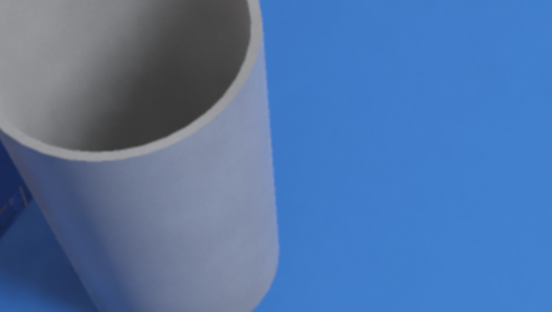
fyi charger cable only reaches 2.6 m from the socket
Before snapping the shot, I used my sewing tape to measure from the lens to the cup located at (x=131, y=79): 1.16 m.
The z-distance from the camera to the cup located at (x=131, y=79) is 1.16 m.
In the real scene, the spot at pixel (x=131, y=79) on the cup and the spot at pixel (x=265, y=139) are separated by 0.05 m, point to point.
